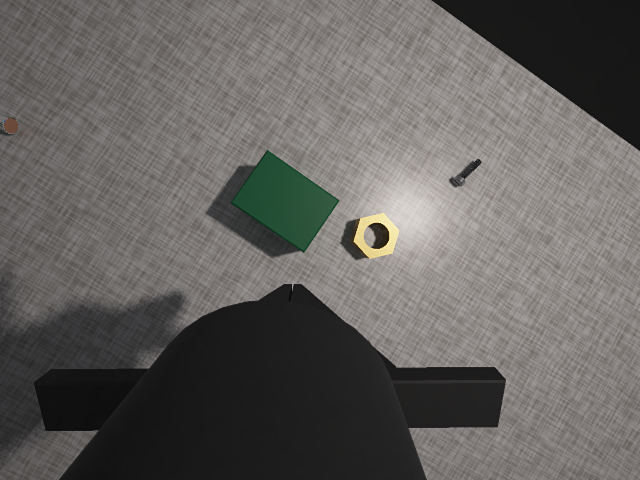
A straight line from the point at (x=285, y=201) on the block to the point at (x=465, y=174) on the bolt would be 0.19m long.
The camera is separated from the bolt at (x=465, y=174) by 0.31m.
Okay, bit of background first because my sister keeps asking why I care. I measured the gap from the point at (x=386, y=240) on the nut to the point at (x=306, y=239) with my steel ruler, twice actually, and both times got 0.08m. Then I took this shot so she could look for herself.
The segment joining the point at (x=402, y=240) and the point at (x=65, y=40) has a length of 0.33m.
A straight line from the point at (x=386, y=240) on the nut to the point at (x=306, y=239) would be 0.08m long.
